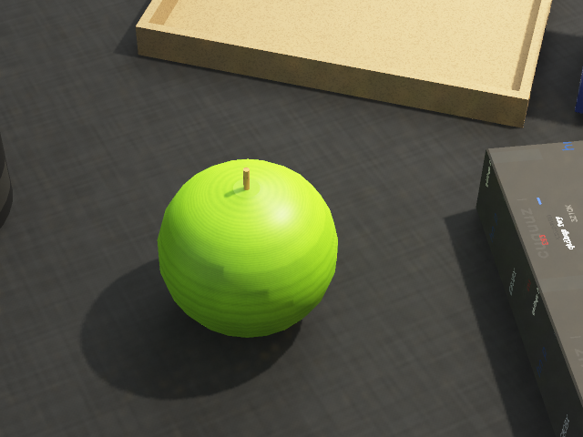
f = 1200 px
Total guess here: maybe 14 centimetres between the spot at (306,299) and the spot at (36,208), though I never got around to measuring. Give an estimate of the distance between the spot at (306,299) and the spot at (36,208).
15.6 centimetres
